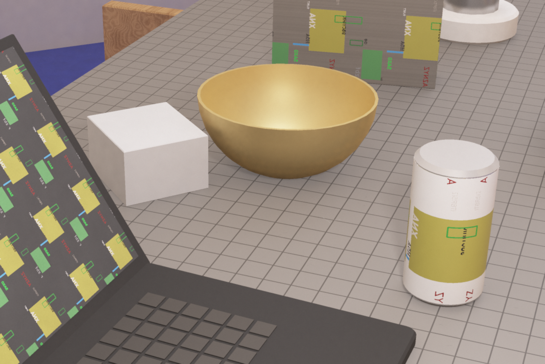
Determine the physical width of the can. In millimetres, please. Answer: 65
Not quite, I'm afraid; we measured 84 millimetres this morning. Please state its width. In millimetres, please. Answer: 84
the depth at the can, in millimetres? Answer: 1036
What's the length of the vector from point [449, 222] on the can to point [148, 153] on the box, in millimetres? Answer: 402
